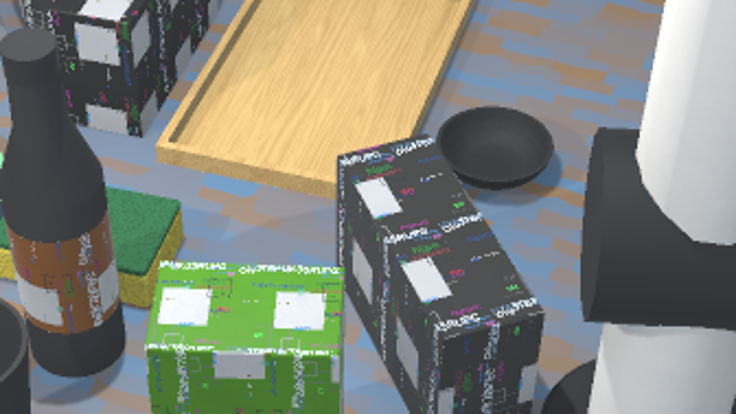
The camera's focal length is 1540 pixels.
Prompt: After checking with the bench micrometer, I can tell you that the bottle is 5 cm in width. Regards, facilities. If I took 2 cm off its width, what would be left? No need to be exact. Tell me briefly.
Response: It works out to 3 cm.

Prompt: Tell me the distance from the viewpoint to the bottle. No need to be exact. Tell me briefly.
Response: 76 cm from the camera.

